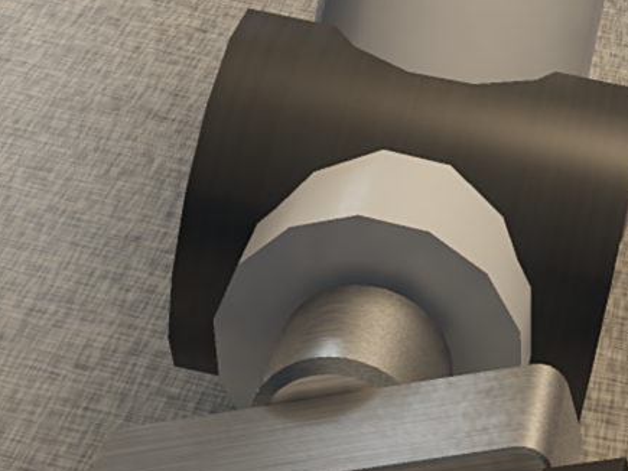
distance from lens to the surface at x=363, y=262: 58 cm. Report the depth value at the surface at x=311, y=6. 108 cm
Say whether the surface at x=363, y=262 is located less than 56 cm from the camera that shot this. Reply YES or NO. NO
